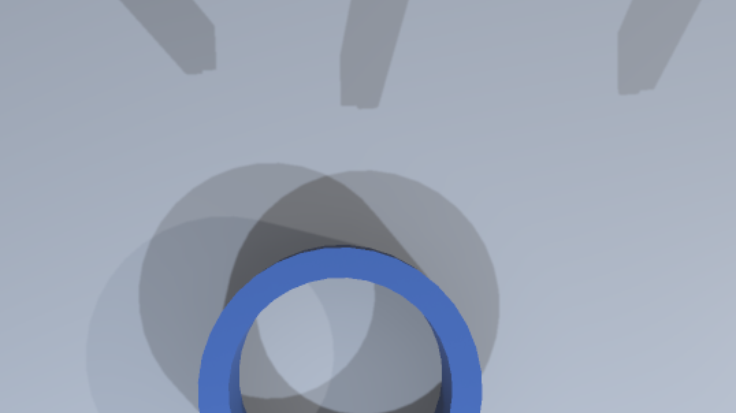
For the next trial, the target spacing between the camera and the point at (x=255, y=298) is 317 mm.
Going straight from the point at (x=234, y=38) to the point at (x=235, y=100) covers 23 mm.
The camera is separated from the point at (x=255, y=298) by 234 mm.
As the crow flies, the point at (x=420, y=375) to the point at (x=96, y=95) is 161 mm.
